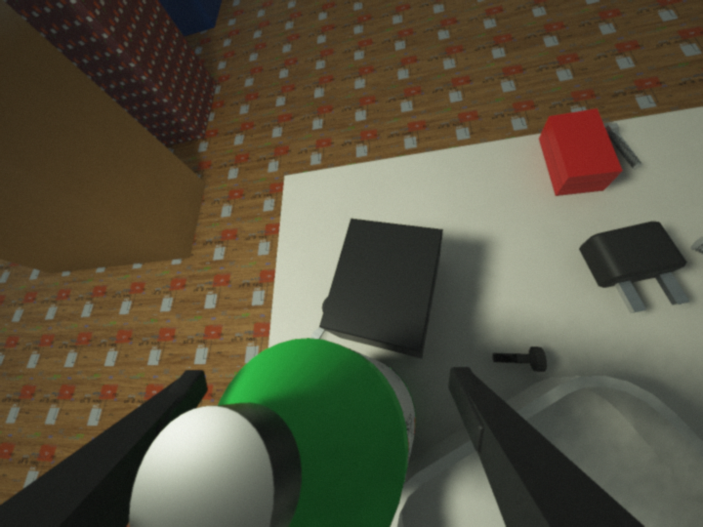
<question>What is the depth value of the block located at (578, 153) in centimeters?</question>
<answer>20.3cm</answer>
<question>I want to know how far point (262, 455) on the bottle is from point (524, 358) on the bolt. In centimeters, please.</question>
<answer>17.3cm</answer>
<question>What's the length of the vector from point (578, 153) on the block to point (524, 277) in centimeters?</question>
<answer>9.3cm</answer>
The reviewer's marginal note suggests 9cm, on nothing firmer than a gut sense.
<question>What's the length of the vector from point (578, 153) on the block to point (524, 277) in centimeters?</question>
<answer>9.3cm</answer>
